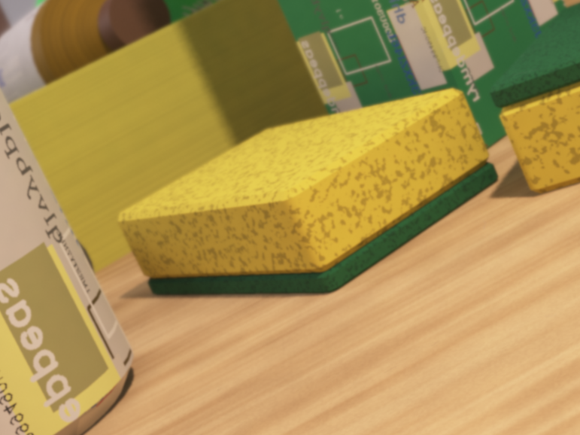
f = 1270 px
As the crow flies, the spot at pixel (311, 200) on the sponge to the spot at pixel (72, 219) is 0.195 metres.
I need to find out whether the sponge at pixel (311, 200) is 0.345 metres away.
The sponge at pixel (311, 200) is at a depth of 0.336 metres.
